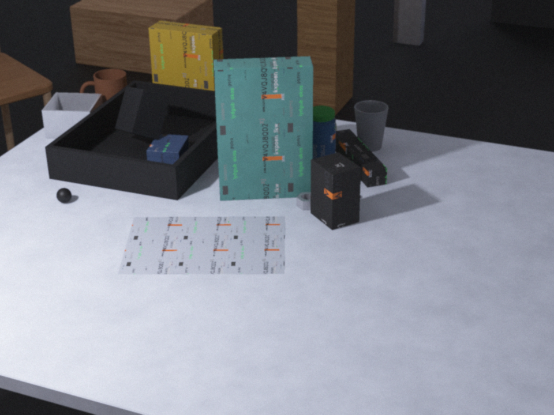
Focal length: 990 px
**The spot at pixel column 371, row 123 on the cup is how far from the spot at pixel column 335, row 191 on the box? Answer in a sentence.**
Going straight from the spot at pixel column 335, row 191 on the box to the spot at pixel column 371, row 123 on the cup covers 35 cm.

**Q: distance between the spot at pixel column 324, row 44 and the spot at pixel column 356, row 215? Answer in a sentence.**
The direct distance between the spot at pixel column 324, row 44 and the spot at pixel column 356, row 215 works out to 224 cm.

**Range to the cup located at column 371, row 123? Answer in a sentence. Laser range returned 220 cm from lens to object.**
The cup located at column 371, row 123 is at a depth of 220 cm.

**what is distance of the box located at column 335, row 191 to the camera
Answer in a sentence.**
The distance between the lens and the box located at column 335, row 191 is 189 cm.

